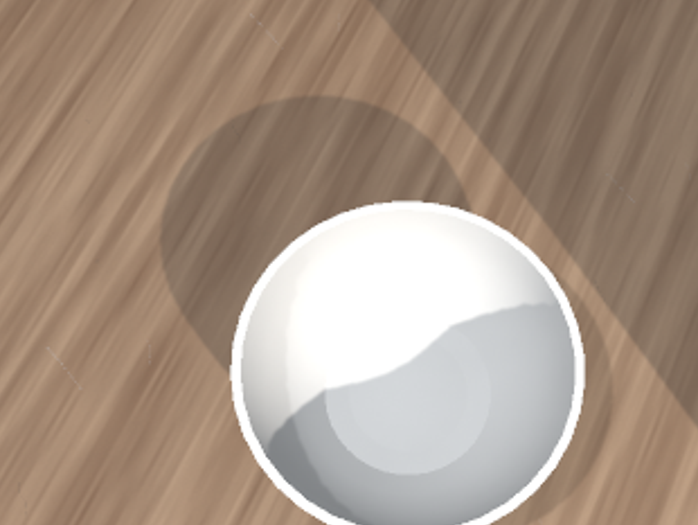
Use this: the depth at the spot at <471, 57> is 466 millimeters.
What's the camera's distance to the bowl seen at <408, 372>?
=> About 400 millimeters
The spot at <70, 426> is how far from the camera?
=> About 404 millimeters
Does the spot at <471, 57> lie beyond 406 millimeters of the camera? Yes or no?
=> Yes
